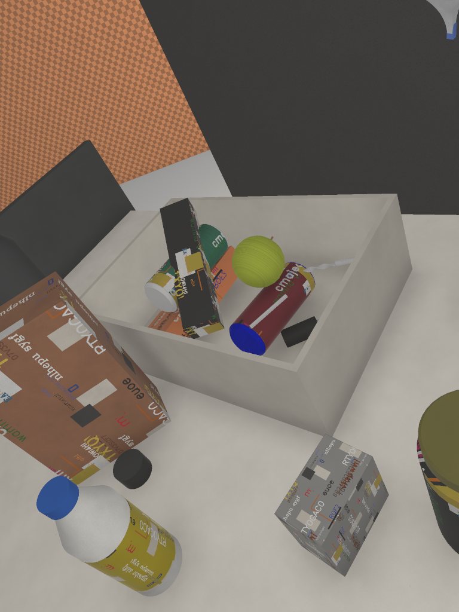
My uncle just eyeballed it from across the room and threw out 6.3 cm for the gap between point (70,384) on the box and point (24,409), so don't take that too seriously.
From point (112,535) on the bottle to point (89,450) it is 19.6 cm.
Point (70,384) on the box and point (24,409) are 5.3 cm apart.
